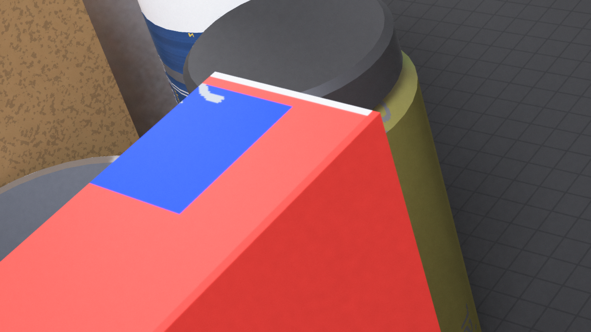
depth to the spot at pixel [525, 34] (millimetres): 549
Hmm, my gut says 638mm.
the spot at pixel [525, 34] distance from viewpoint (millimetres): 549
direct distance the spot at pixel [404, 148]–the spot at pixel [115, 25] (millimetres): 183
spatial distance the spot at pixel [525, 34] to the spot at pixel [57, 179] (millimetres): 244
